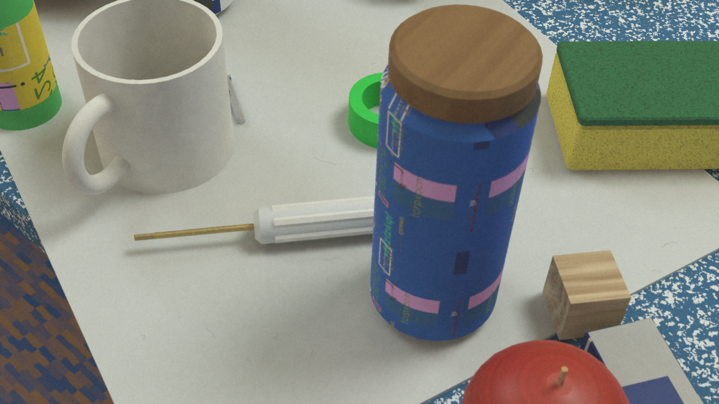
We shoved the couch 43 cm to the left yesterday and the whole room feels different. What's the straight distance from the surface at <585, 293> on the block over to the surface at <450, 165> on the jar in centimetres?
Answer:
~12 cm
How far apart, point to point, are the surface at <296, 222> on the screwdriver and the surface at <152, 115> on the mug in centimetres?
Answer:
~9 cm
